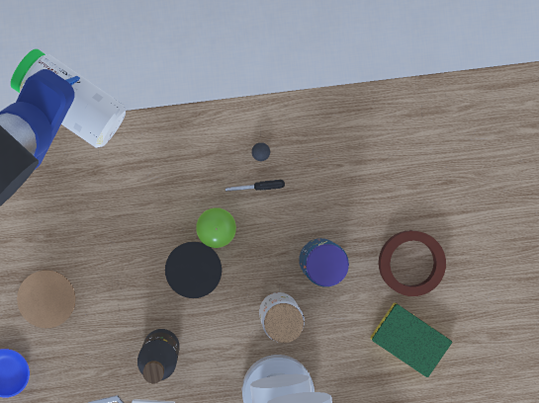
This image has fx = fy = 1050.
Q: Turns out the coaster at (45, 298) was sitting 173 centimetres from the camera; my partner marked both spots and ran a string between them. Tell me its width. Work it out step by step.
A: Distance ≈ 173.0 cm (from the question)
Endpoints: (17, 299), (74, 299)
Apparent size = 74 - 17 = 57 px
Actual size = distance * apparent size / focal length = 173.0 * 57 / 1050 = 9.4 cm
